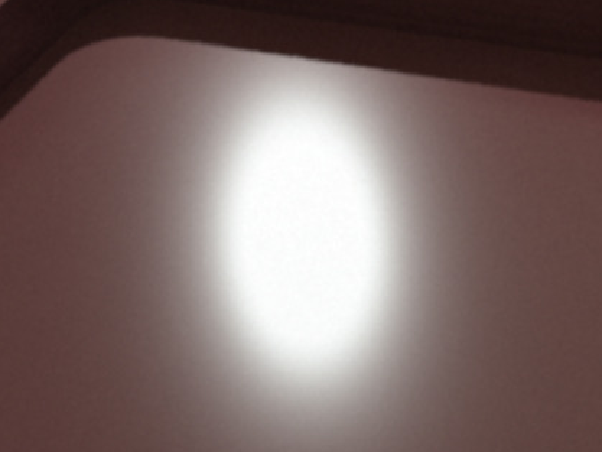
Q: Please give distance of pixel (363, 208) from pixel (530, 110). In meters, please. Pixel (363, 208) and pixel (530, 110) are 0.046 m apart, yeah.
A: 0.046 m.
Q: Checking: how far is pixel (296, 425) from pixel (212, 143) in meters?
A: 0.076 m.
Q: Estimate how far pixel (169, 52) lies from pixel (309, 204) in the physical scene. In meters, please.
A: 0.063 m.
